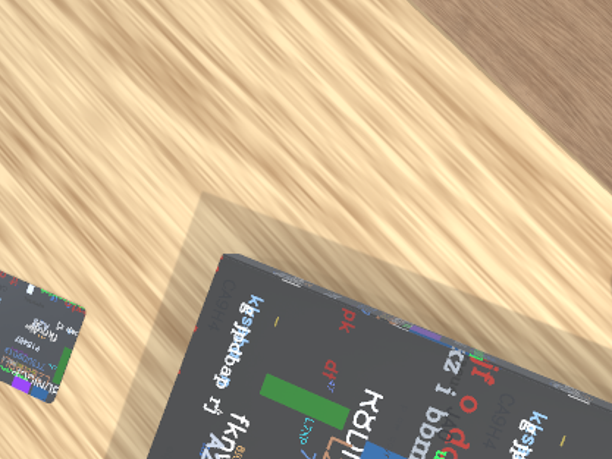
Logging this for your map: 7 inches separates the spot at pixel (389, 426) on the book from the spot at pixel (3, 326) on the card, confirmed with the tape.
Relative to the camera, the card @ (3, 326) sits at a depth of 13 inches.
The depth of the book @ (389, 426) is 11 inches.
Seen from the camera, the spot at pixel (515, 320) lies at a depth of 11 inches.
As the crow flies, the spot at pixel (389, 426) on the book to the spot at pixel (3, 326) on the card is 7 inches.
